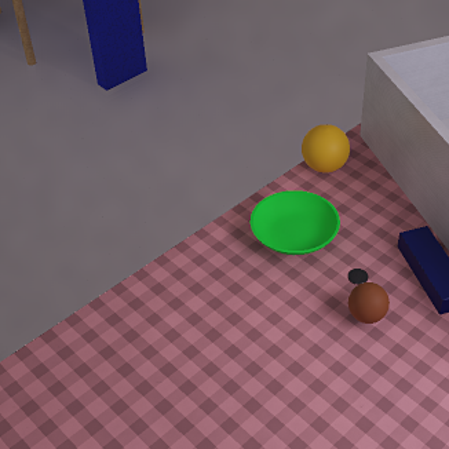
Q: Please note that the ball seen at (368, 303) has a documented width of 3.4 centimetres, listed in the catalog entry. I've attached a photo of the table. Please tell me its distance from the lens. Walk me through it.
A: Physical span ~ 3.4 cm (from the question)
Opposite edges: (349, 303), (389, 303)
Apparent span = 389 - 349 = 40 px
Focal length ~ 790 px
Distance from the camera = focal length * physical span / apparent span = 790 * 3.4 / 40 = 67.2 cm
